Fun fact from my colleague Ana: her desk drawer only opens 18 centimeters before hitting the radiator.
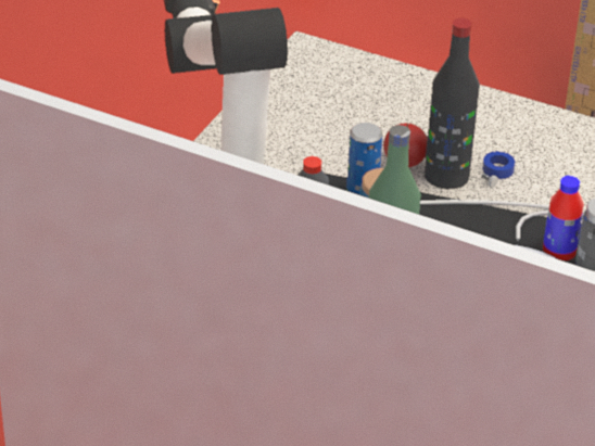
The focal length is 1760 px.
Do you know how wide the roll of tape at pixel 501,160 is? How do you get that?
Depth ≈ 292.6 cm
Endpoints: (483, 162), (514, 166)
Size in the image = √((514 - 483)² + (166 - 162)²) = 31 px
Actual size = depth × size in the image / focal length = 292.6 × 31 / 1760 = 5.2 cm
